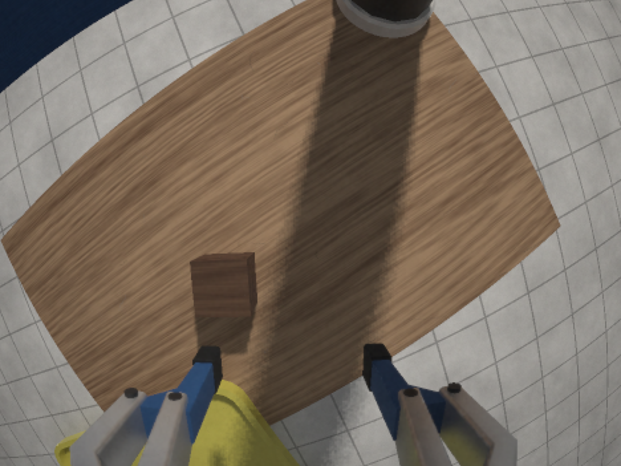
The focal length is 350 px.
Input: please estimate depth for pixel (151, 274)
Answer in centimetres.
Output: About 27.9 cm
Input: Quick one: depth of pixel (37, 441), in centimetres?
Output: About 28.9 cm
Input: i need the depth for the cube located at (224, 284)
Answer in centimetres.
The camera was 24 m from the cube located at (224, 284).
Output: It looks closer to 24 cm, so I'd double-check that 24 m.
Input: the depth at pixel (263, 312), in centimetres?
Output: About 28.4 cm
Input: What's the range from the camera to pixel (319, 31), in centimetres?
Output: About 26.9 cm
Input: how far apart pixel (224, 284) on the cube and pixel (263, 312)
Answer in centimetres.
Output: About 5.7 cm
